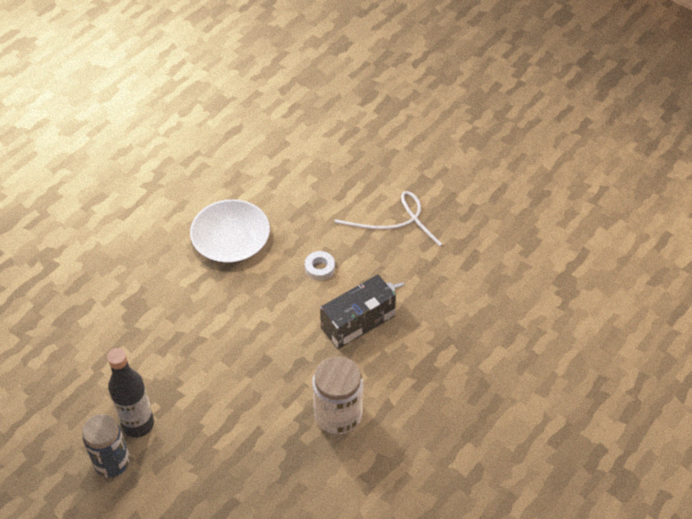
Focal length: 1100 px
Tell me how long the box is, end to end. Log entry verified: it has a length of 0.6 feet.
Based on your figure, 0.6 feet.
